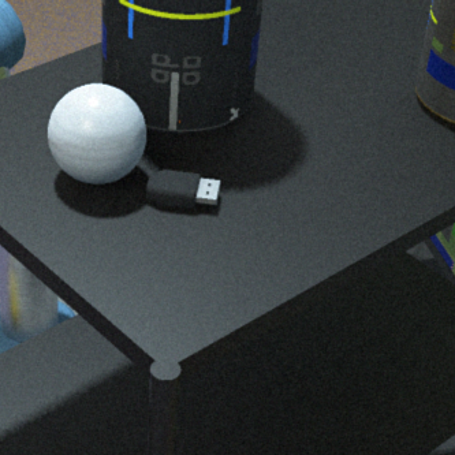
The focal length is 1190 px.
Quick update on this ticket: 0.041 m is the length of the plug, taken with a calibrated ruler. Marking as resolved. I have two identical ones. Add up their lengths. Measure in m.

0.082 m

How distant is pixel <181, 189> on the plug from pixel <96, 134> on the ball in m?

Roughly 0.06 m

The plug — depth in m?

Roughly 0.694 m

